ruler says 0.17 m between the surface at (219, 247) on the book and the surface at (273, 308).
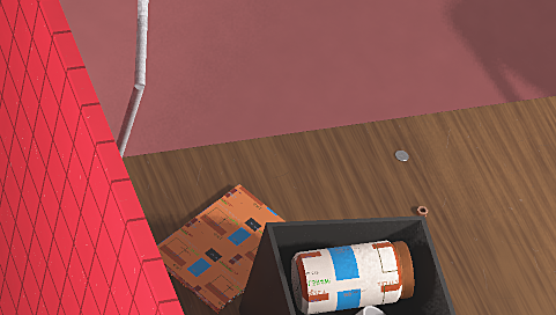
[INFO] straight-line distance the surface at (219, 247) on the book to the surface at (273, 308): 0.17 m.
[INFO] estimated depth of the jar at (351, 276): 2.33 m.
